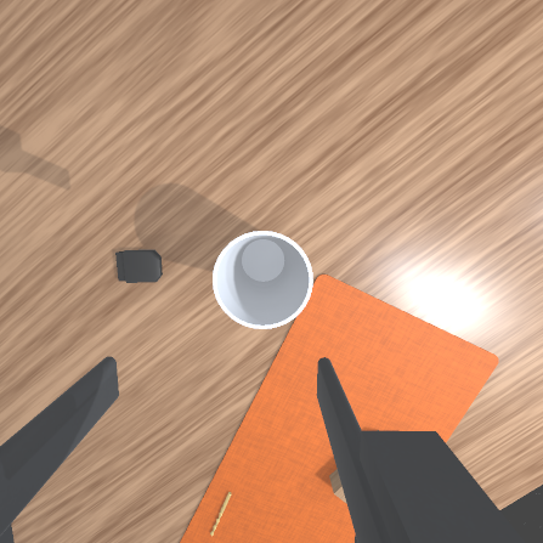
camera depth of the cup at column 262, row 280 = 32.2 cm.
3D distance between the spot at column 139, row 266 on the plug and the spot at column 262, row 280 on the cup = 12.9 cm.
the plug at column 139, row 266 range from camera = 30.9 cm.
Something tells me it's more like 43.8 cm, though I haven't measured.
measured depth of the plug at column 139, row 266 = 30.9 cm.
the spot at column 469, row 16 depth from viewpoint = 28.5 cm.
